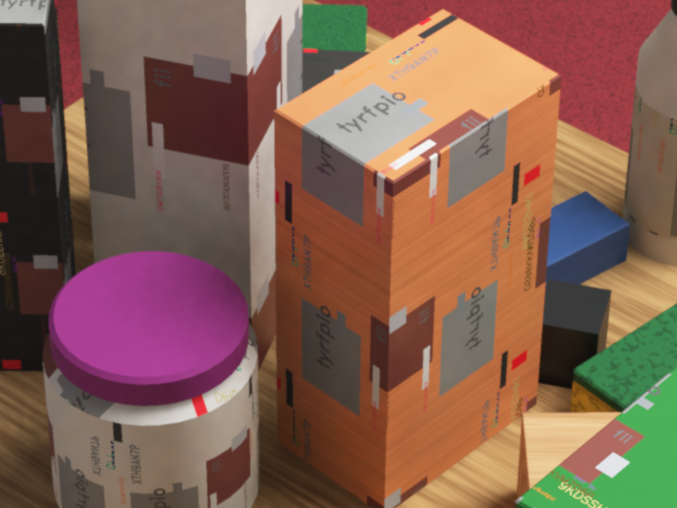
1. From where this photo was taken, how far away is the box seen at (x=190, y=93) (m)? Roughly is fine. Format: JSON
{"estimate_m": 1.08}
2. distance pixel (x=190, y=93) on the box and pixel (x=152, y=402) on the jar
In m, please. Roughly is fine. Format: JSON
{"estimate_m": 0.13}
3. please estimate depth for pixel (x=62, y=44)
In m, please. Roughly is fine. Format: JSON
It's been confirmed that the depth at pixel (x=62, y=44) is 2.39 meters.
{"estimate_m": 2.39}
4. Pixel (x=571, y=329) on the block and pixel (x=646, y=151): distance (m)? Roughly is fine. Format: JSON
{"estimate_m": 0.1}
